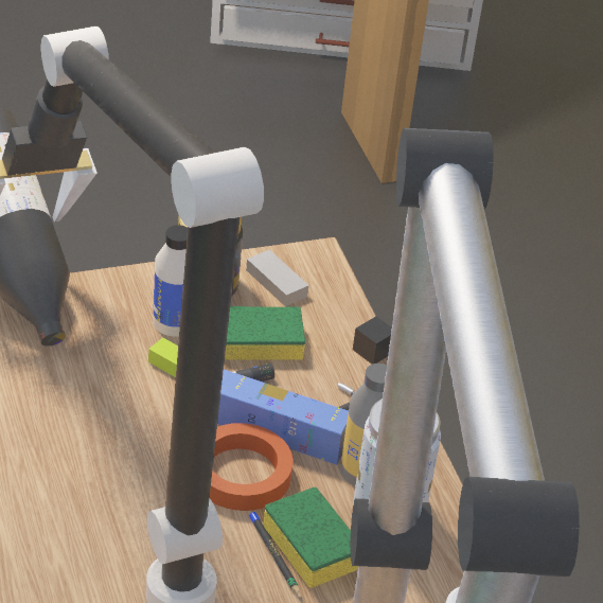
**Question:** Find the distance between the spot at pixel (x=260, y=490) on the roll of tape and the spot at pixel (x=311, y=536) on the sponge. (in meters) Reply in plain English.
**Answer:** A straight line from the spot at pixel (x=260, y=490) on the roll of tape to the spot at pixel (x=311, y=536) on the sponge would be 0.09 meters long.

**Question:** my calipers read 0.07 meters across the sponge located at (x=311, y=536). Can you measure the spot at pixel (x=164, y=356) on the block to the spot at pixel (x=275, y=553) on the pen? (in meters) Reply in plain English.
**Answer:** The 3D distance between the spot at pixel (x=164, y=356) on the block and the spot at pixel (x=275, y=553) on the pen comes to 0.31 meters.

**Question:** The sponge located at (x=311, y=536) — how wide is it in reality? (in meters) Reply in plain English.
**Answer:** The sponge located at (x=311, y=536) has a width of 0.07 meters.

